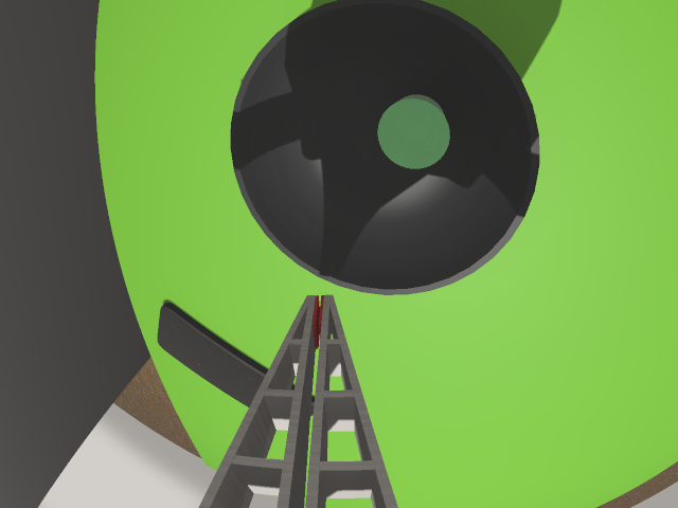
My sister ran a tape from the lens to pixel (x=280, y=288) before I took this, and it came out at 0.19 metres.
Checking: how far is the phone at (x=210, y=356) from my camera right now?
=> Roughly 0.246 metres
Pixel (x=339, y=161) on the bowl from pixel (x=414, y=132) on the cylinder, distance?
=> Roughly 0.05 metres
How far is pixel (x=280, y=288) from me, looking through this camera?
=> 0.19 metres
